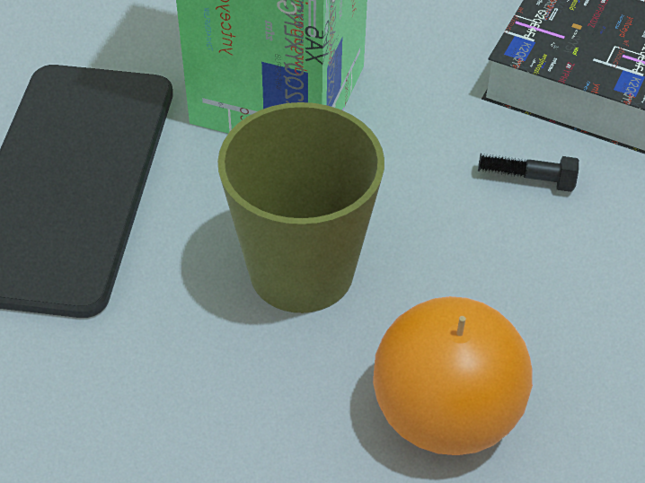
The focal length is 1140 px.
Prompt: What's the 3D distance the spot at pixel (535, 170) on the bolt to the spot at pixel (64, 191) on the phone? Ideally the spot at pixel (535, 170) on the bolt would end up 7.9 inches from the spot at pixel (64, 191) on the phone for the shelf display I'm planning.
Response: It comes to 9.2 inches.

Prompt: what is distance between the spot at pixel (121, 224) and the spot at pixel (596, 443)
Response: Estimated: 9.5 inches.

